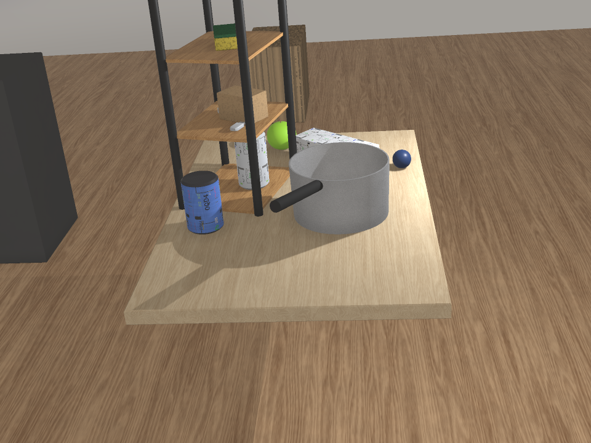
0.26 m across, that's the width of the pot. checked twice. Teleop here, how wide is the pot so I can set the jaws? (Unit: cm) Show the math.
Physical size = 26.0 cm (your figure)
Answer: 26.0 cm
